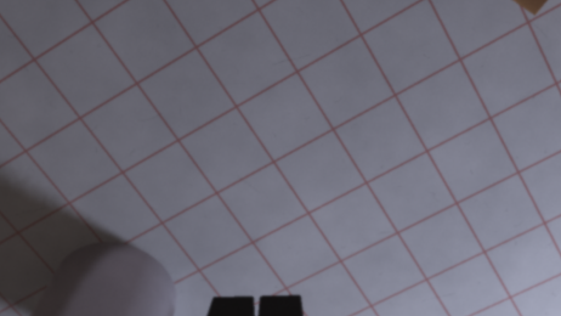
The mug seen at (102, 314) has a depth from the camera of 13.5 in.
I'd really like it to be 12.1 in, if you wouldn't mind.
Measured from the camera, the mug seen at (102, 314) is 13.5 in away.
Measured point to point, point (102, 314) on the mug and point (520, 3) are 9.9 in apart.
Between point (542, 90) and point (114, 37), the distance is 9 in.
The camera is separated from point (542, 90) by 14 in.
